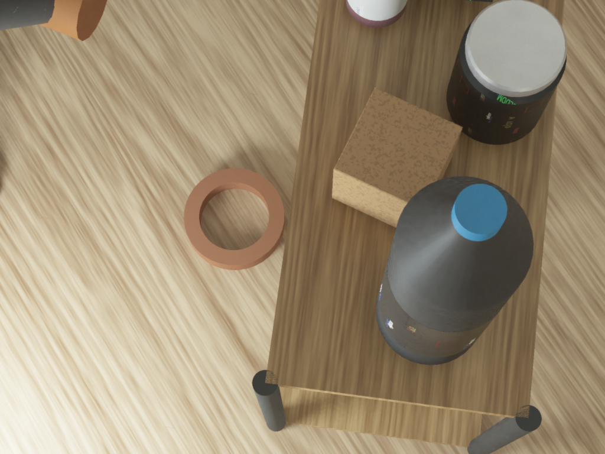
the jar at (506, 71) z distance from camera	91.3 centimetres.
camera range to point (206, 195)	131.5 centimetres.
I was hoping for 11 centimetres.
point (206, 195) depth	131.5 centimetres.
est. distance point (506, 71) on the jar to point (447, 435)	48.2 centimetres.
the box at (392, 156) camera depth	94 centimetres.
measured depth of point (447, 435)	125.9 centimetres.
